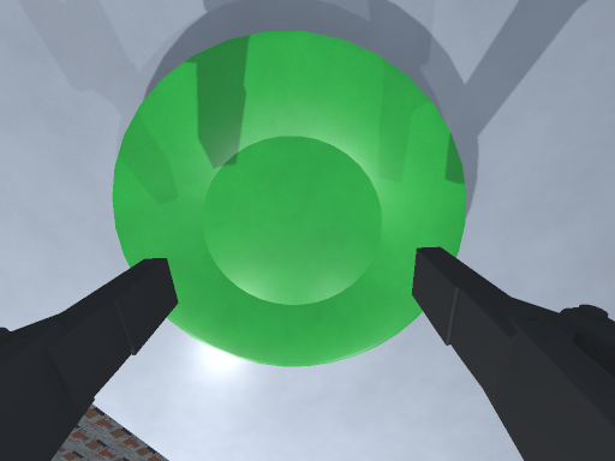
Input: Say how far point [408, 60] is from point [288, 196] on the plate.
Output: Roughly 91 millimetres in a straight line.
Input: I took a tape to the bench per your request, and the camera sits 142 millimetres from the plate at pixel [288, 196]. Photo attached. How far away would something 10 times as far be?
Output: That comes to 1420 millimetres.
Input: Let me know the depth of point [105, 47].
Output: Depth: 119 millimetres.
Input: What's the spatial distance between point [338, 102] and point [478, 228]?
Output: It comes to 116 millimetres.
